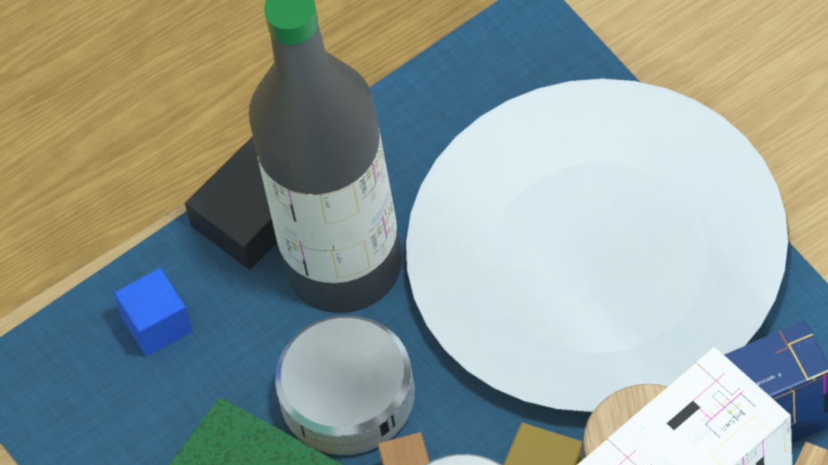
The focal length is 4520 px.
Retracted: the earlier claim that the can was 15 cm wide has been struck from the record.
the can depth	281 cm
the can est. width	8 cm
